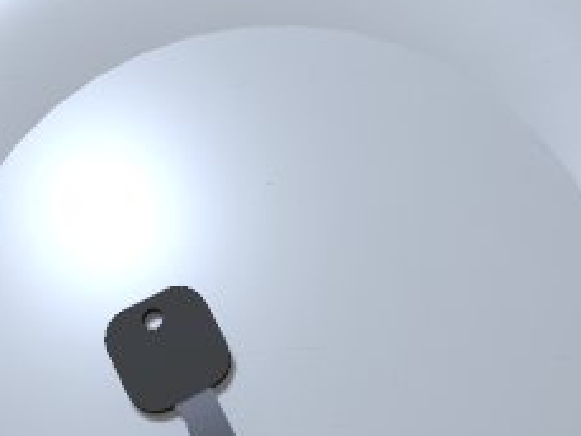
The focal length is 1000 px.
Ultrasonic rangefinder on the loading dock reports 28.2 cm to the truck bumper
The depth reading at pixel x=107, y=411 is 18.2 cm.
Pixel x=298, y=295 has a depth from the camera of 19 cm.
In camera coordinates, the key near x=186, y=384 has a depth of 18.1 cm.
